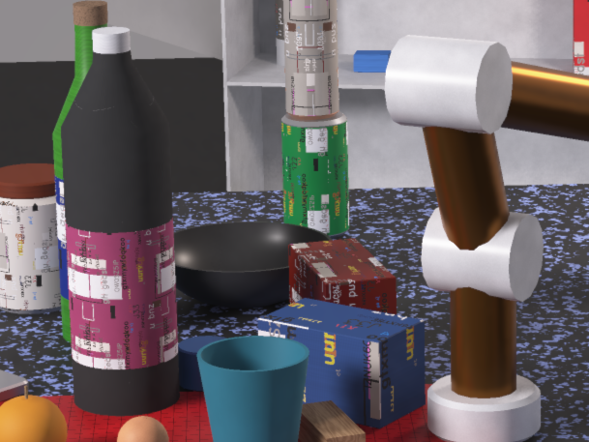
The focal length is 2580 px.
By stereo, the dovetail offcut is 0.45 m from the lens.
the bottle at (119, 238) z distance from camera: 2.06 m
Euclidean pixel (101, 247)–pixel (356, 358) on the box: 0.22 m
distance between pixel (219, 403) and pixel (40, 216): 0.45 m
